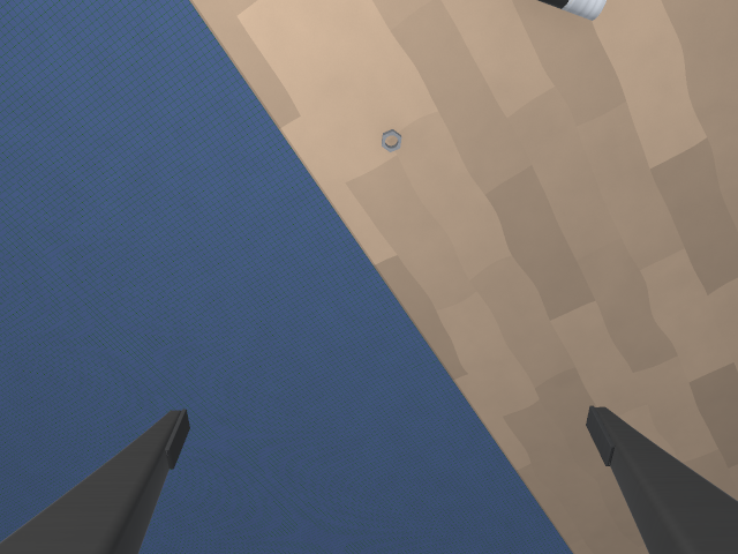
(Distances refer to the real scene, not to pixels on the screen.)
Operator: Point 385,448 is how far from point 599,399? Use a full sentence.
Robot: A straight line from point 599,399 to point 385,448 would be 119.2cm long.
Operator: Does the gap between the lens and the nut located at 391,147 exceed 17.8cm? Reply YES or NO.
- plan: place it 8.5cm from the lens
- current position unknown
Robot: YES.
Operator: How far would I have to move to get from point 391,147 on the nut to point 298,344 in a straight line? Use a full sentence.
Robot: The segment joining point 391,147 on the nut and point 298,344 has a length of 111.1cm.
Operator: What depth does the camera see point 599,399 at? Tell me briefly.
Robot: The range from the camera to point 599,399 is 51.1cm.
